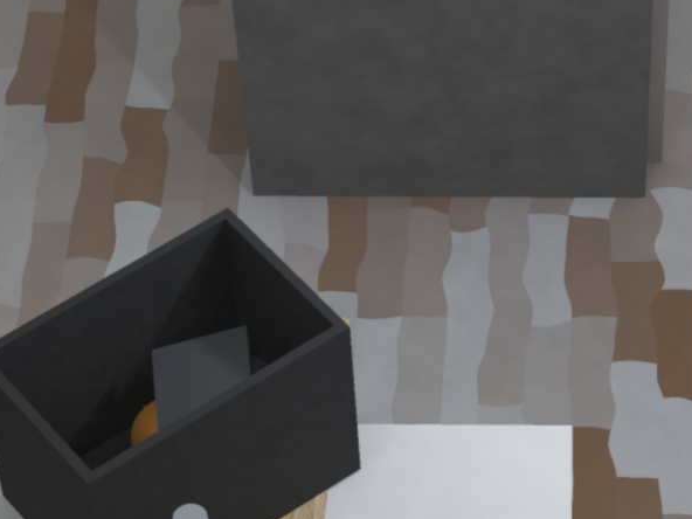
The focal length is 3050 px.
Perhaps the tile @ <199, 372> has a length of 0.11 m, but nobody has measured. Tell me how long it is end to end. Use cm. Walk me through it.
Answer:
Distance from the camera ≈ 298.6 cm
Endpoints: (155, 390), (252, 364)
Size in the image = √((252 − 155)² + (390 − 364)²) = 100 px
Actual size = distance from the camera × size in the image ÷ focal length = 298.6 × 100 ÷ 3050 = 9.8 cm
